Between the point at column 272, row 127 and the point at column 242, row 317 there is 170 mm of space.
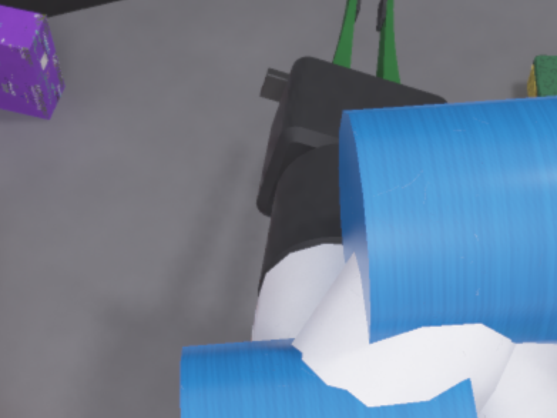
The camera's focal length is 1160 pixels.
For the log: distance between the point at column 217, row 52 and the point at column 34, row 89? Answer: 116 mm
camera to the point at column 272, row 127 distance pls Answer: 472 mm
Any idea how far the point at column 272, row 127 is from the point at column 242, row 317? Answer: 170 mm
